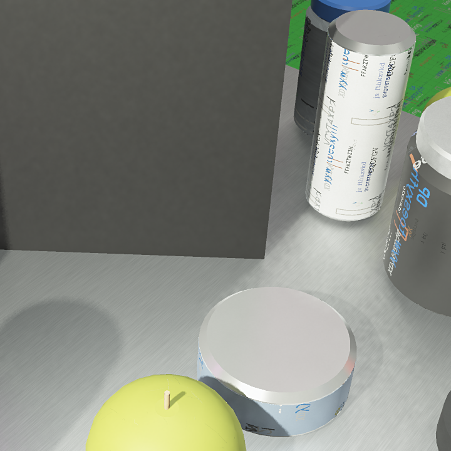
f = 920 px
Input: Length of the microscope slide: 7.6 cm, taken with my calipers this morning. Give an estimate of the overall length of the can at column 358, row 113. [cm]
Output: 13.9 cm
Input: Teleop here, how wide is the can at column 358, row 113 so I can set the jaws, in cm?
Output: 5.1 cm
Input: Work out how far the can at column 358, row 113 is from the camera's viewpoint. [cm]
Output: 56.2 cm
